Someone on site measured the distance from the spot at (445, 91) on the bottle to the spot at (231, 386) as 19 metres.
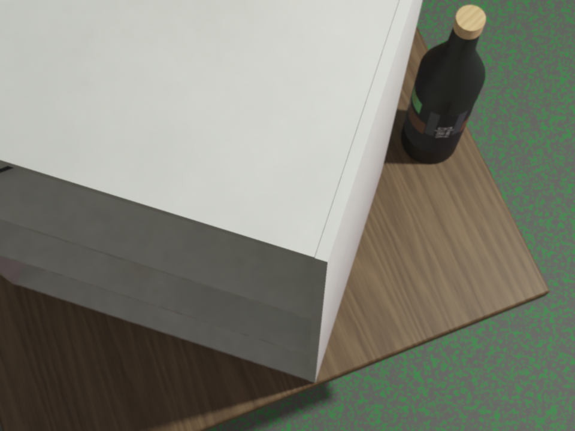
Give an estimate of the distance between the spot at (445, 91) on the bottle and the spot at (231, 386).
That 19 metres doesn't fit this picture. I'd estimate 0.437 metres.
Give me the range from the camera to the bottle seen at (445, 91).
0.948 metres.
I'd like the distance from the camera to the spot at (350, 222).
0.66 metres.
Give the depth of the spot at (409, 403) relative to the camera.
1.669 metres.
